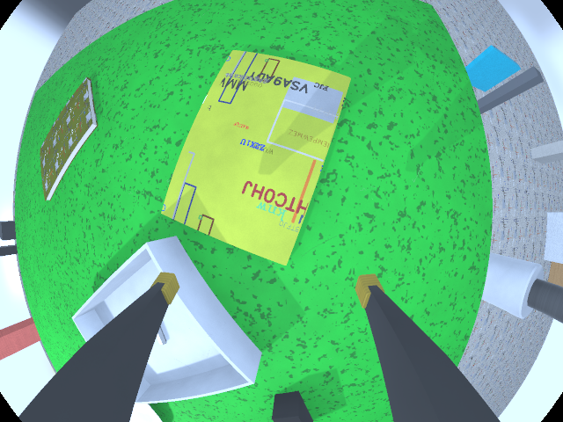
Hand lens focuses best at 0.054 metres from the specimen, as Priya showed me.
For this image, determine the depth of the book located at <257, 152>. around 0.157 metres
